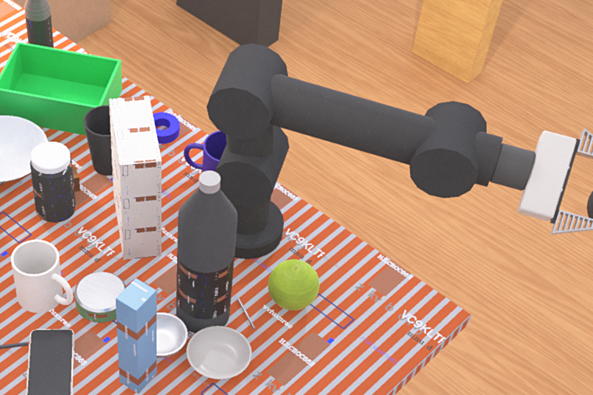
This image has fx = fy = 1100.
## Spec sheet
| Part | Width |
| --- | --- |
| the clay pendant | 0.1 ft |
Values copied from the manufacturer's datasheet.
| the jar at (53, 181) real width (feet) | 0.2 |
